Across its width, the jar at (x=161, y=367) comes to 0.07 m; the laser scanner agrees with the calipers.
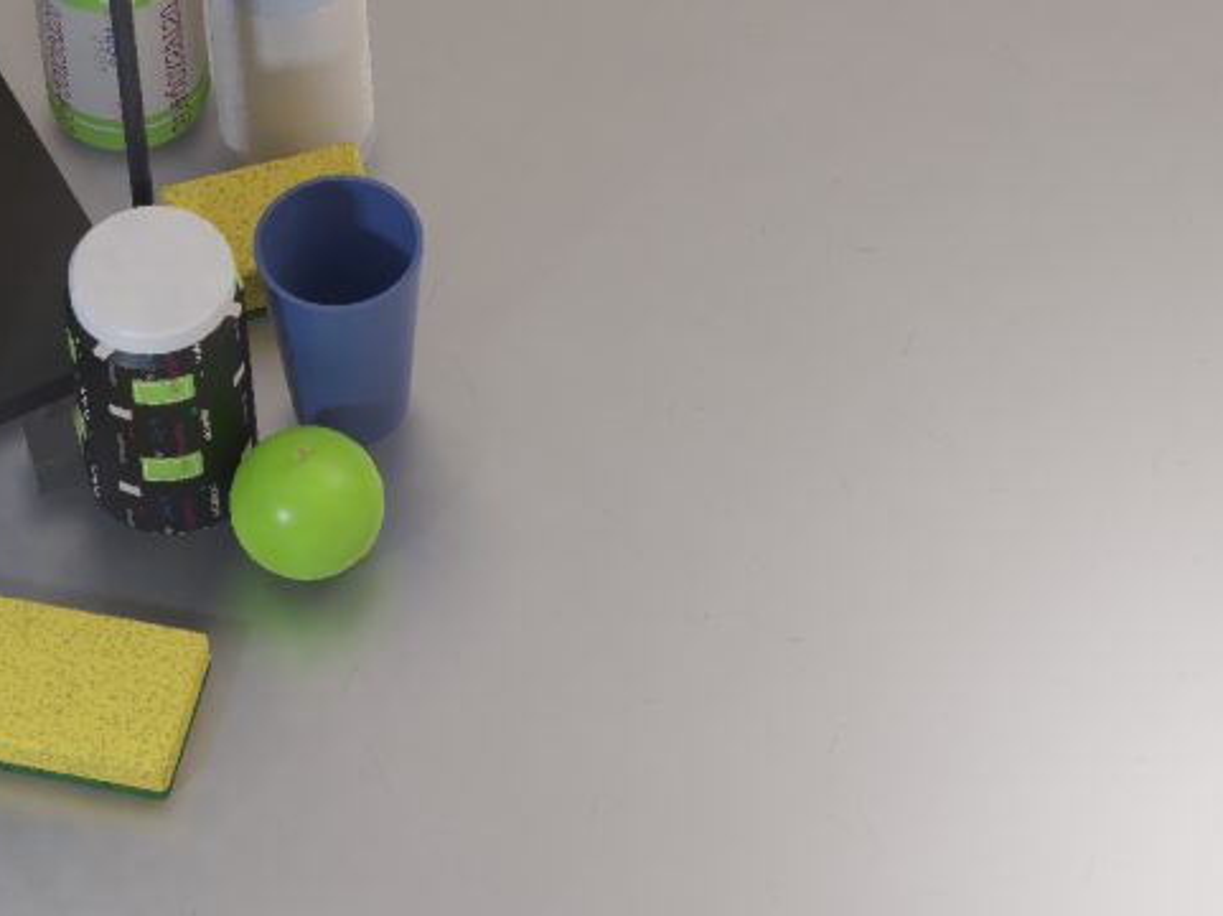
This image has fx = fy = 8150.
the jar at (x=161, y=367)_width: 0.07 m.
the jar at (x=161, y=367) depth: 3.23 m.
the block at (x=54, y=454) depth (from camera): 3.34 m.
